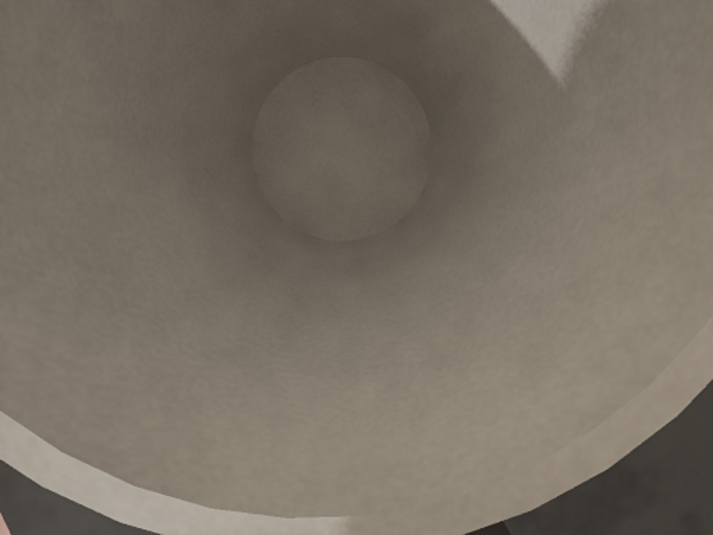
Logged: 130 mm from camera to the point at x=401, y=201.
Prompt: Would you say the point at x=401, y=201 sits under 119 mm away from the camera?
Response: no

